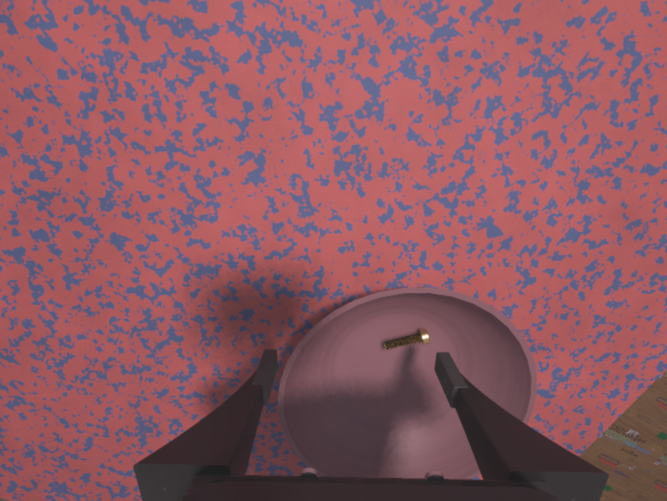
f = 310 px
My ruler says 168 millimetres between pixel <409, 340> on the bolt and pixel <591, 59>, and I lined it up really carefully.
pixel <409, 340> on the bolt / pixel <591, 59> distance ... 168 millimetres
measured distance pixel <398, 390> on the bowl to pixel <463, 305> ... 78 millimetres
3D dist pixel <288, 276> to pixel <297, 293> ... 12 millimetres
